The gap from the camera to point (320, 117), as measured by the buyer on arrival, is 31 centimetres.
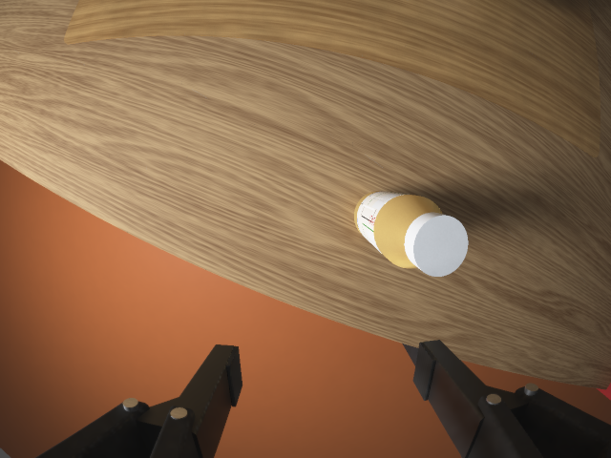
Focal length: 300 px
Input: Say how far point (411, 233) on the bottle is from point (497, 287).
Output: Point (411, 233) on the bottle and point (497, 287) are 27.2 centimetres apart.
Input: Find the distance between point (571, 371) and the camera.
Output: Relative to the camera, point (571, 371) sits at a depth of 37.4 centimetres.
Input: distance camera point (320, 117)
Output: The scene depth at point (320, 117) is 31 centimetres.
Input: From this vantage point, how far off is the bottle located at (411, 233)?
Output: In camera coordinates, the bottle located at (411, 233) has a depth of 17.2 centimetres.
